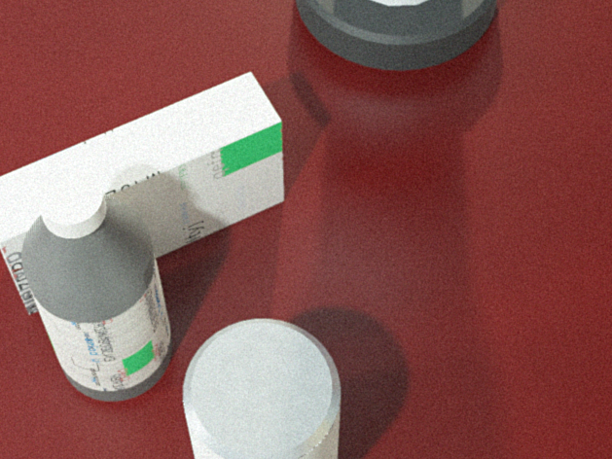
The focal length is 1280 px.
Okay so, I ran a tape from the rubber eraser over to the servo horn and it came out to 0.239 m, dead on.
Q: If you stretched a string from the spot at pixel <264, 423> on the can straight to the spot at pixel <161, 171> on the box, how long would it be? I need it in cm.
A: Estimated: 16.4 cm.
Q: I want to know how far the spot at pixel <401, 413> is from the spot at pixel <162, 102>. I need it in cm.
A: About 25.5 cm, straight-line.
